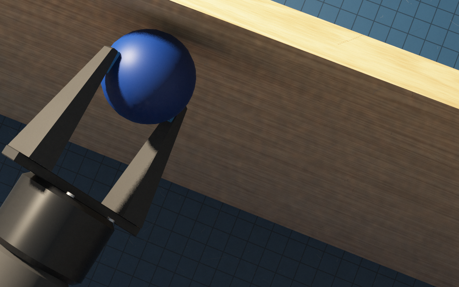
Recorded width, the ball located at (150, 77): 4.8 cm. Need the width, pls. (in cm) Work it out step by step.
Physical span = 4.8 cm (as stated)
So the width is 4.8 cm.
